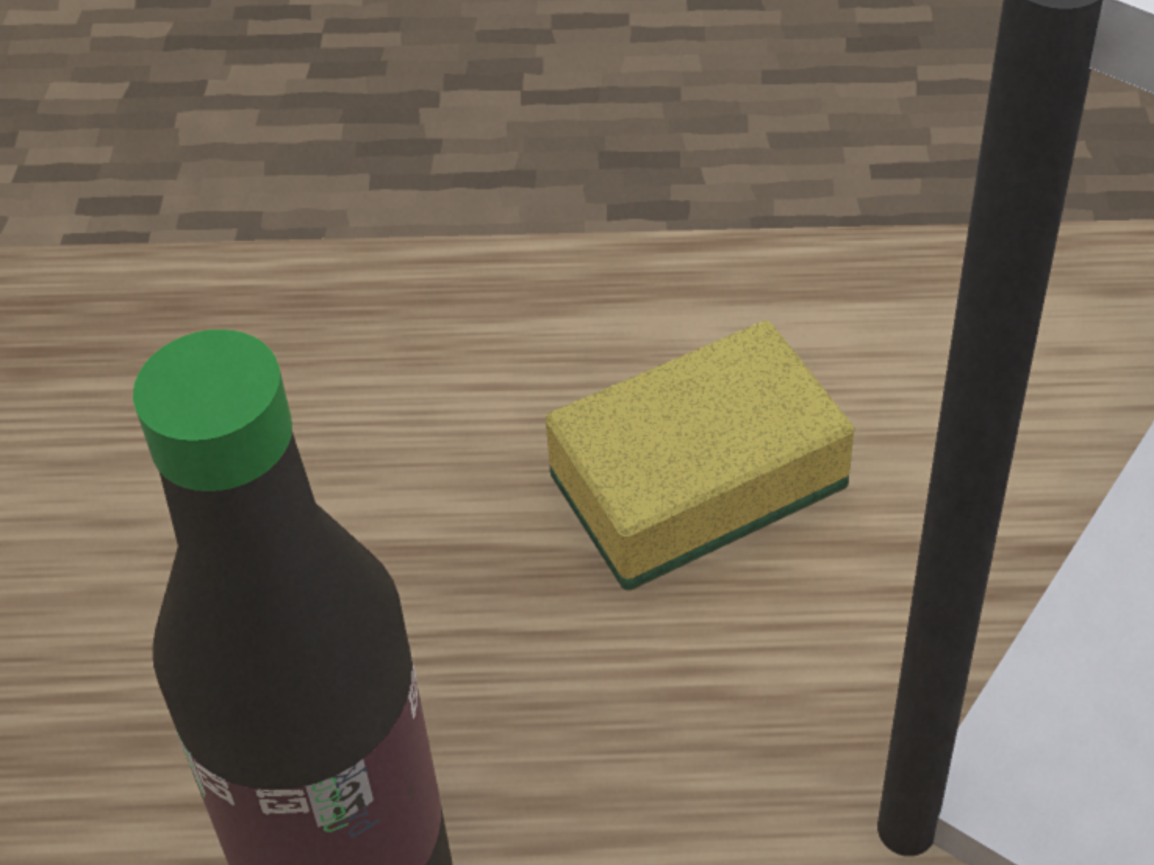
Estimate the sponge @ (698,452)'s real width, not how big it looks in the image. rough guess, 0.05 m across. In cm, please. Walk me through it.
Distance from the camera: about 62.9 cm
Edges: (661, 364), (742, 535)
Span in pixels = sqrt((742 - 661)^2 + (535 - 364)^2) = 189 px
Focal length: about 1820 px
Real span = distance from the camera * span in pixels / focal length = 62.9 * 189 / 1820 = 6.5 cm
